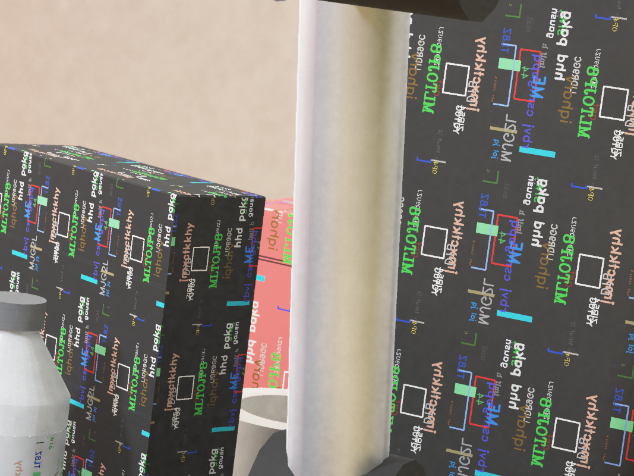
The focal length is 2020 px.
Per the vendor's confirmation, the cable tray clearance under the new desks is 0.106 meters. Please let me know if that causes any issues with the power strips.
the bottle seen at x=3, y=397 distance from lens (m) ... 0.944
